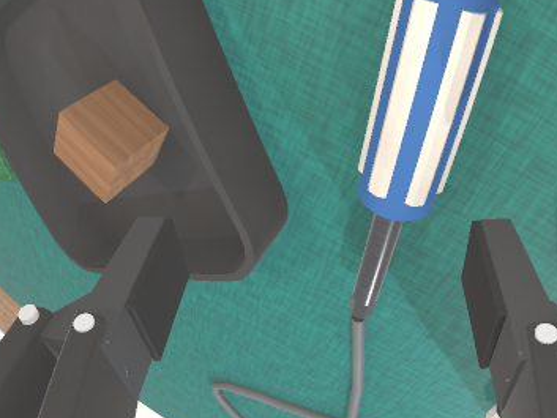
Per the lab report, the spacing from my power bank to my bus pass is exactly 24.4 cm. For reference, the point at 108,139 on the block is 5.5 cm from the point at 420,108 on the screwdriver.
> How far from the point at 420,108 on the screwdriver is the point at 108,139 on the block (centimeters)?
5.5 cm
